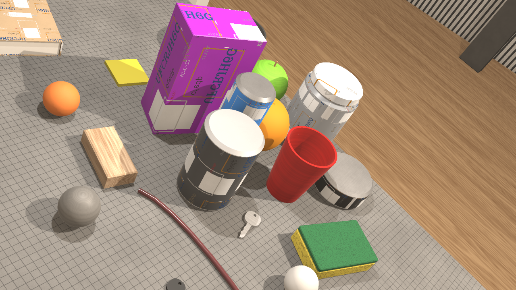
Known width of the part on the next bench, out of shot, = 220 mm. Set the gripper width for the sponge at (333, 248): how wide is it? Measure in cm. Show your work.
Distance from the camera ≈ 64.9 cm
Edges: (329, 222), (339, 275)
Apparent span = √((339 − 329)² + (275 − 222)²) = 54 px
Focal length ≈ 510 px
Actual span = distance from the camera × apparent span ÷ focal length = 64.9 × 54 ÷ 510 = 6.9 cm
